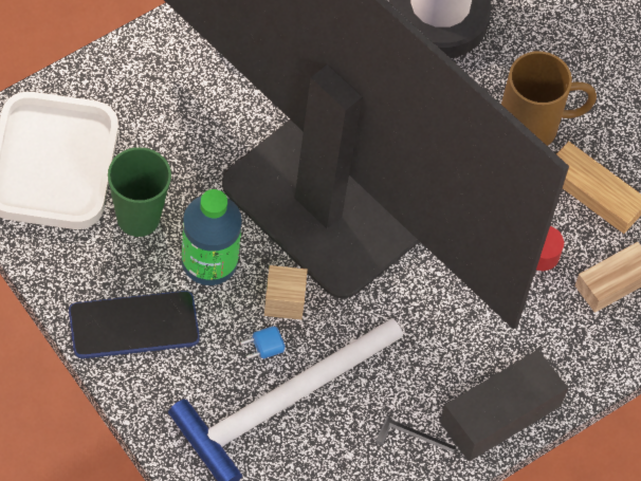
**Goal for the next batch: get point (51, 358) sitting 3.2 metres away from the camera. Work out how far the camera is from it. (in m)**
Depth: 3.82 metres.

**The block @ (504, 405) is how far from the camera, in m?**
It's roughly 2.91 metres from the lens.

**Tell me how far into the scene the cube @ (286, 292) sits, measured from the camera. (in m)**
It's about 2.96 metres away.

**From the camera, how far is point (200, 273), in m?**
About 2.98 metres.

